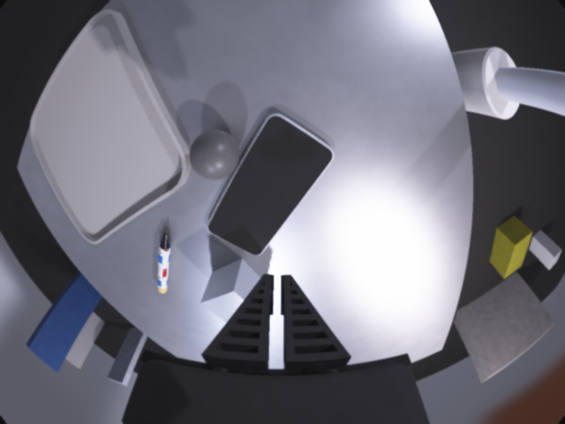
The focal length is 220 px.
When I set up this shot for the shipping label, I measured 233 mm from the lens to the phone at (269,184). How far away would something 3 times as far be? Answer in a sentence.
It works out to 699 mm.

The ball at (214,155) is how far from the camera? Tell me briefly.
Depth: 179 mm.

